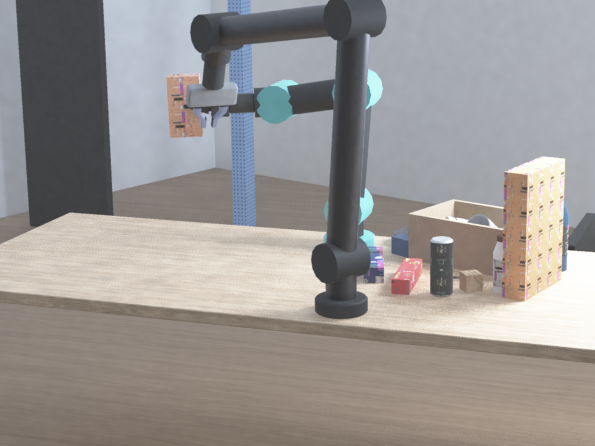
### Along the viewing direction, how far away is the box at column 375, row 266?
338 cm

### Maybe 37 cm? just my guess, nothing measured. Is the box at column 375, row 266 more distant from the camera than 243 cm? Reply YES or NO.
YES

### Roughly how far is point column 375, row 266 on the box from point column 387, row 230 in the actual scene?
296 cm

